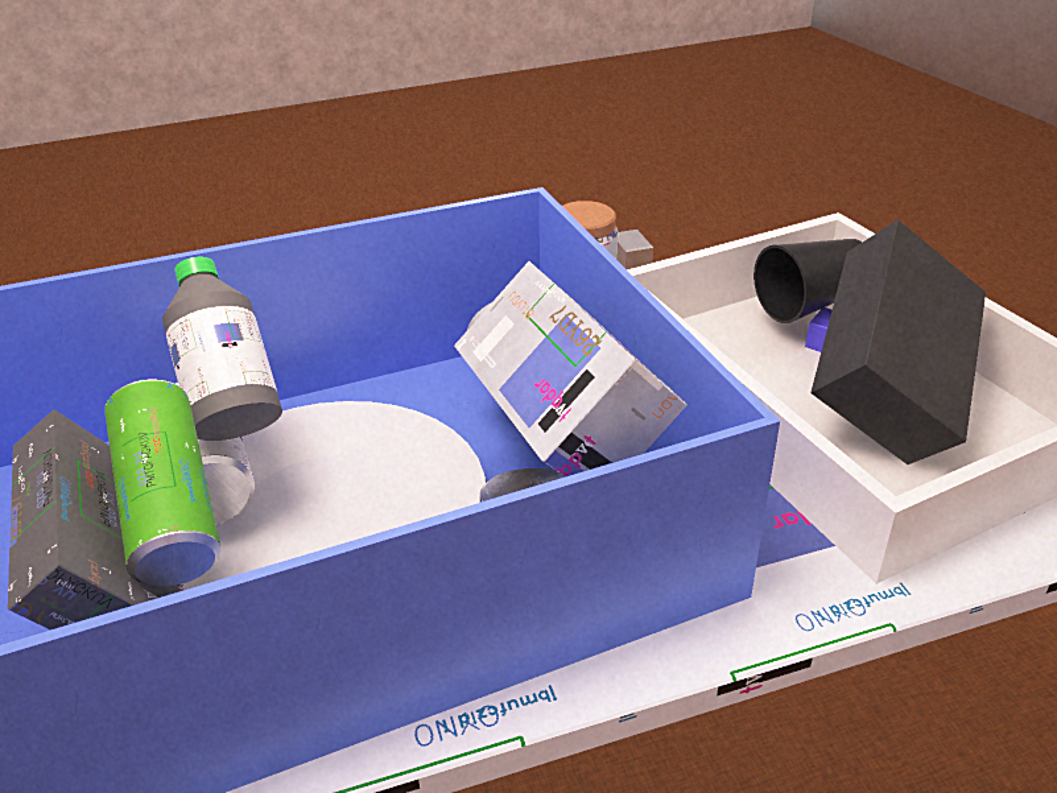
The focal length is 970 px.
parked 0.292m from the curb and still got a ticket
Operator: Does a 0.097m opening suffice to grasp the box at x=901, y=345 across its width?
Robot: No.
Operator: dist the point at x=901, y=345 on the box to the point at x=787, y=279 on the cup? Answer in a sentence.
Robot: The point at x=901, y=345 on the box and the point at x=787, y=279 on the cup are 0.241m apart.
